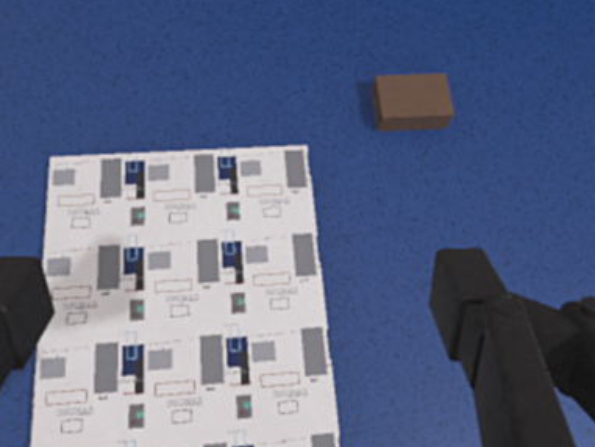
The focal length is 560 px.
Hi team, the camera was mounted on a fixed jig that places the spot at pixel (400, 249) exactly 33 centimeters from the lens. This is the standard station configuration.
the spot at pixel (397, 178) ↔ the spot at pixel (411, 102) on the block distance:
4.8 centimeters
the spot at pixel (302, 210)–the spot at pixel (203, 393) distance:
11.3 centimeters
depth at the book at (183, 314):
29.6 centimeters
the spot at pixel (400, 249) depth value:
33 centimeters
